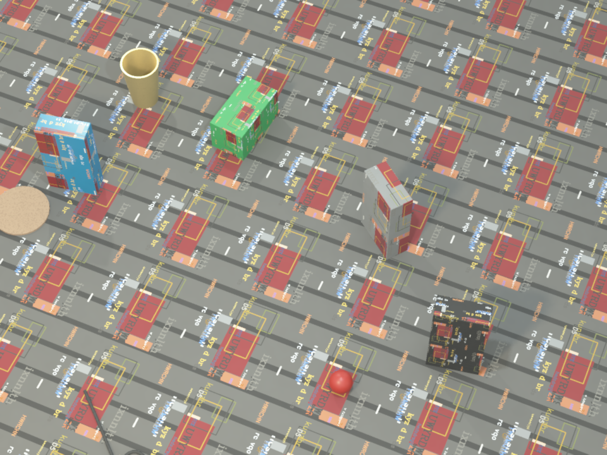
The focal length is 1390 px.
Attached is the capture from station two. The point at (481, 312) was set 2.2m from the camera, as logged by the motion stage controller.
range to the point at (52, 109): 2.64m
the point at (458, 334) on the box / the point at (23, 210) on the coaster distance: 0.83m
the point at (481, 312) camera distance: 2.2m
